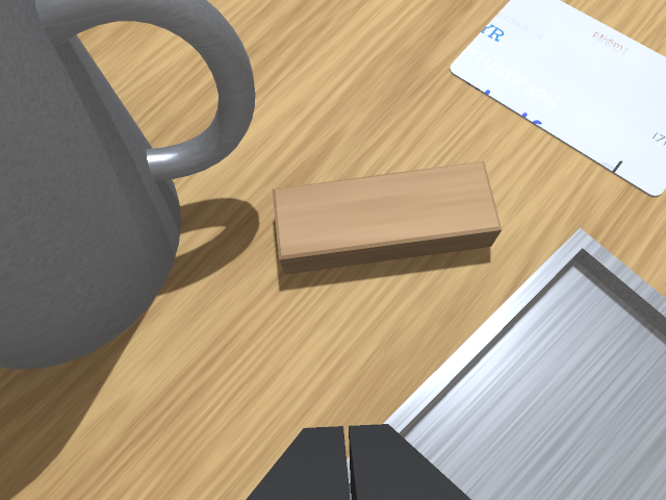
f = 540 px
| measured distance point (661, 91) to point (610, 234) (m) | 0.062 |
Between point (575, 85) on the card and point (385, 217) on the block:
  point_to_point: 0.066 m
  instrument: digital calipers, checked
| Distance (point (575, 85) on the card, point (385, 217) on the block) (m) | 0.066 |
